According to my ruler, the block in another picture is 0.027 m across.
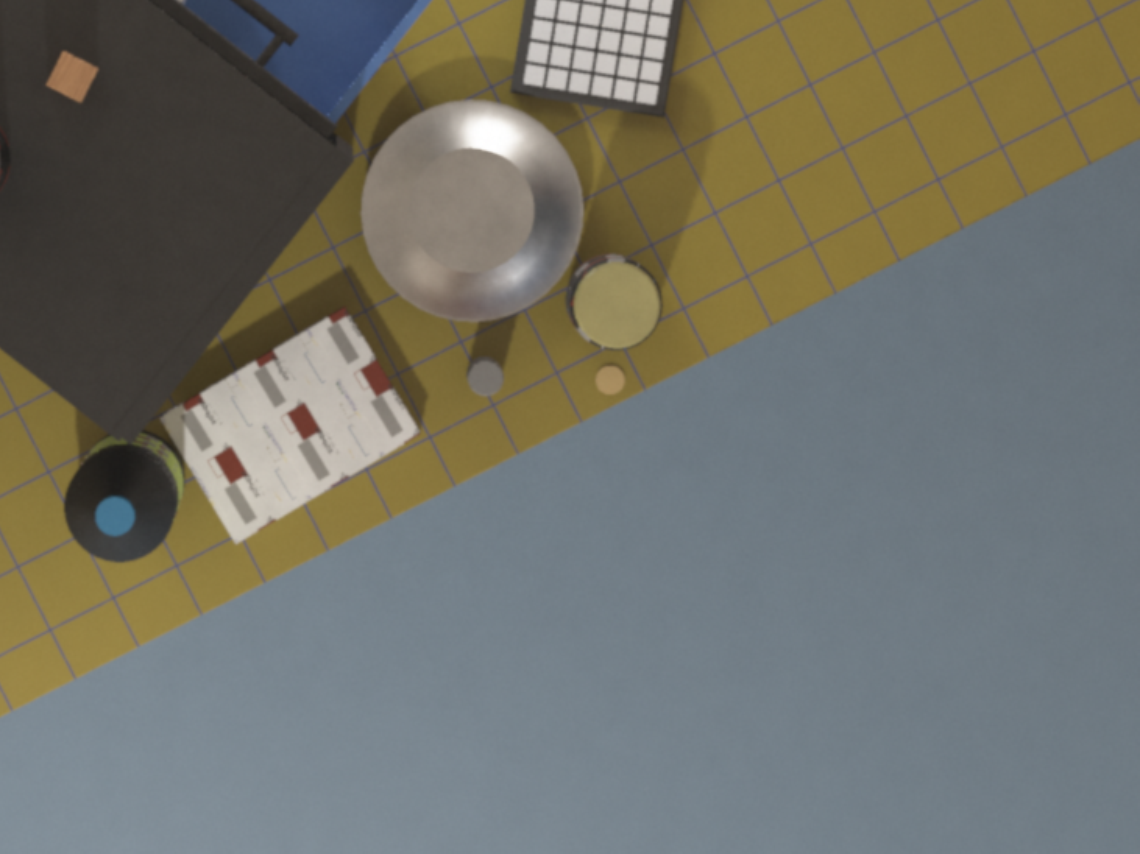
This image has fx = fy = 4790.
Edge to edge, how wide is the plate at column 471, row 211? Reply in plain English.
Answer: Edge to edge, the plate at column 471, row 211 spans 0.18 m.
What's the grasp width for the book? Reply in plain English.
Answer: The book has a width of 0.12 m.
